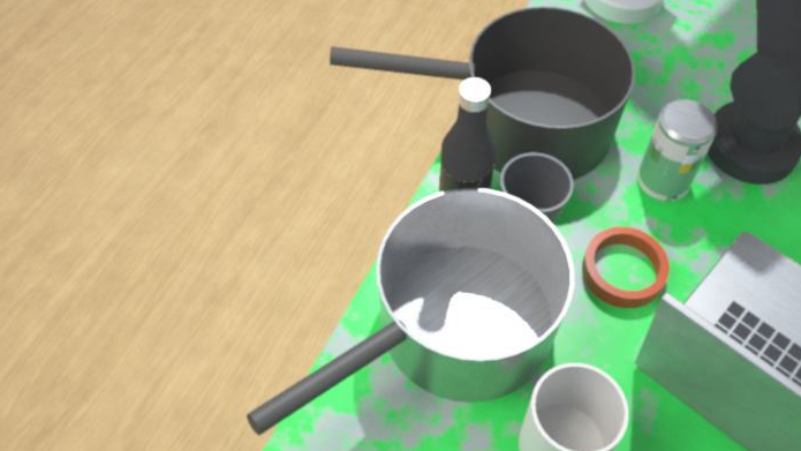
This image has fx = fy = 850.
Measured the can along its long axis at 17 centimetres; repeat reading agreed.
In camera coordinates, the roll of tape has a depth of 132.4 centimetres.
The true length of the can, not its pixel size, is 17 centimetres.
